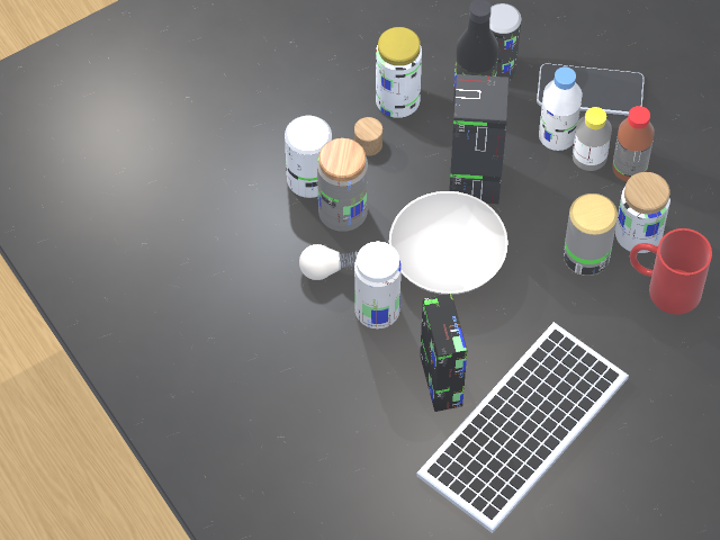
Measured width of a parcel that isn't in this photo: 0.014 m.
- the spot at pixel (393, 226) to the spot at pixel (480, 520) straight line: 0.5 m
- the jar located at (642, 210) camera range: 3.2 m
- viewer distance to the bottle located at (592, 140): 3.3 m
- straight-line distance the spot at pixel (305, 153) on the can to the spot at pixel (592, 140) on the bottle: 0.4 m
